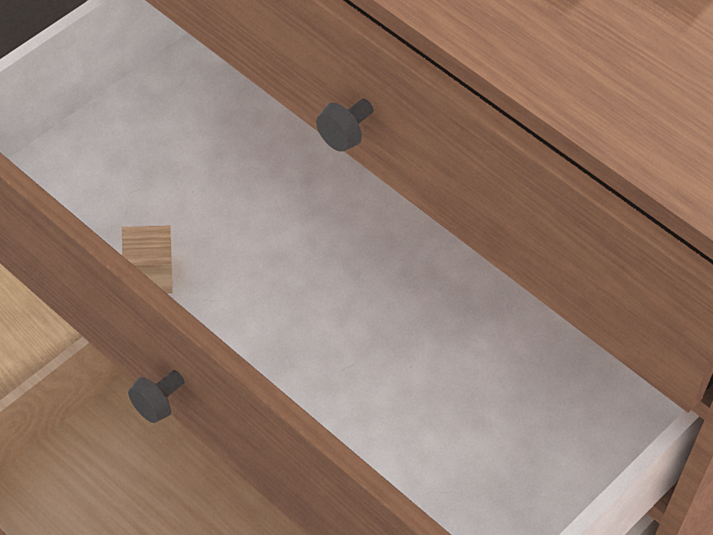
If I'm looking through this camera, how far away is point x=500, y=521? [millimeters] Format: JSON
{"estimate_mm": 1025}
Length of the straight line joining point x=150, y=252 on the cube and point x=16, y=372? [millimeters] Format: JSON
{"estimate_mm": 451}
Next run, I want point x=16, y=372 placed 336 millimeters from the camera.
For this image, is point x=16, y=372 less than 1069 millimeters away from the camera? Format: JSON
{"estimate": false}
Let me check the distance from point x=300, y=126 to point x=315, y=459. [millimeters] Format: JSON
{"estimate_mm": 318}
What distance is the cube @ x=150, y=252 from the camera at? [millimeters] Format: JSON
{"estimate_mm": 1084}
